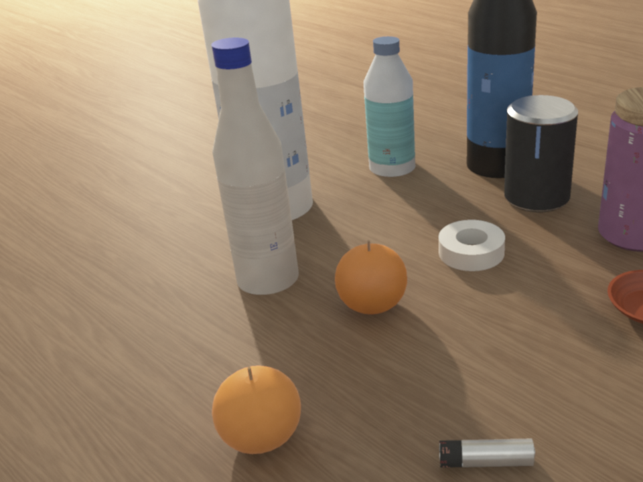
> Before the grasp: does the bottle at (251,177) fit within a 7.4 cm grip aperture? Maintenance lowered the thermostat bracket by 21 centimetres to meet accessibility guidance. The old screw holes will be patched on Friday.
Yes
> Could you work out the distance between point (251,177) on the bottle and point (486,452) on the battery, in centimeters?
30.3 cm
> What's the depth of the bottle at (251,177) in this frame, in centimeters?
64.3 cm
